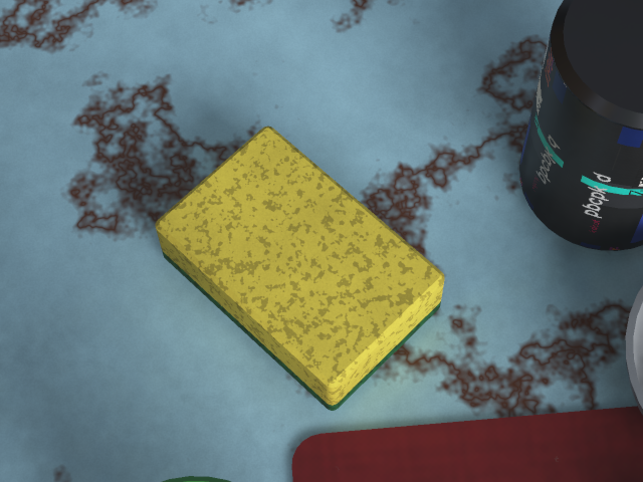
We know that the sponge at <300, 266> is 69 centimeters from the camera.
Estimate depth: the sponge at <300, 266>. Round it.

69 centimeters.

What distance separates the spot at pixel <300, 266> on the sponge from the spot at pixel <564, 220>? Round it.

14 centimeters.

